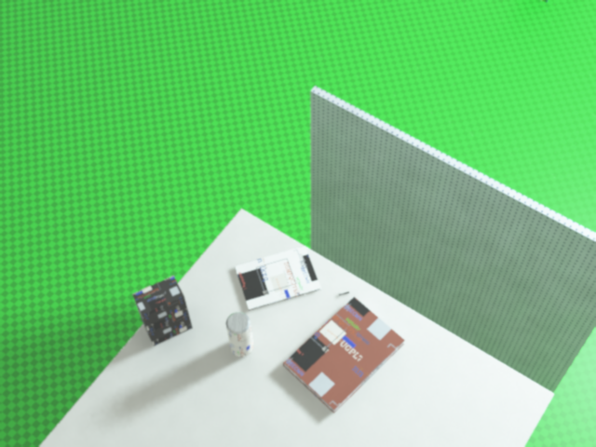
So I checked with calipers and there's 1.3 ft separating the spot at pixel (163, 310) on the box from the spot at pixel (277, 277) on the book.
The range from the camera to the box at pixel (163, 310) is 8.1 ft.
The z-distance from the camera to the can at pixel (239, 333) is 8.1 ft.
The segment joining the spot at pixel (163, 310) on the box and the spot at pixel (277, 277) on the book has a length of 1.3 ft.
